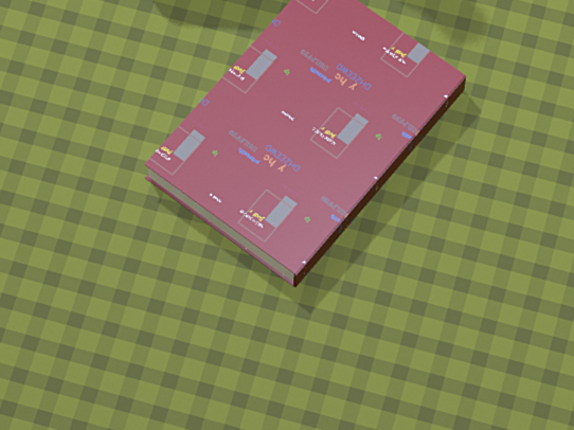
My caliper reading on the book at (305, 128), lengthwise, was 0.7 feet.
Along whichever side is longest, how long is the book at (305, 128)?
0.7 feet
